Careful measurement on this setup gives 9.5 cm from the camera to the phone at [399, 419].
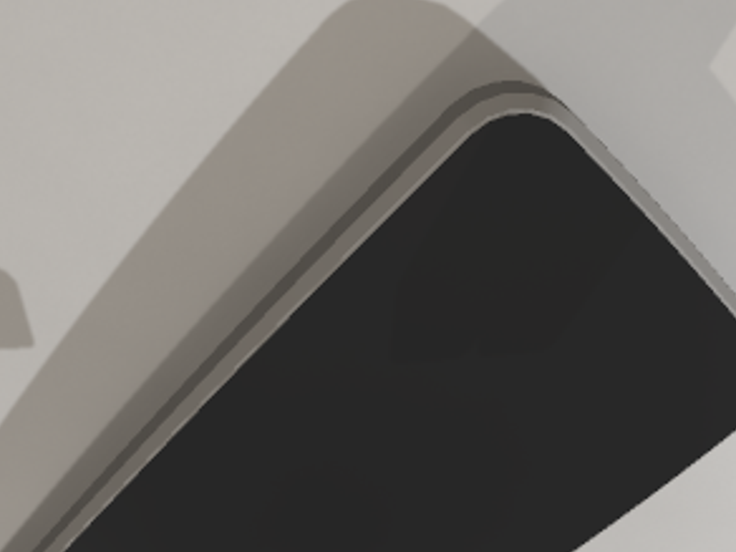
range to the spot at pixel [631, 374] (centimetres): 9.4
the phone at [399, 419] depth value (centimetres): 9.5
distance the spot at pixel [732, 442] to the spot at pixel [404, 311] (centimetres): 6
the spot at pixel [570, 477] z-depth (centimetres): 10.2
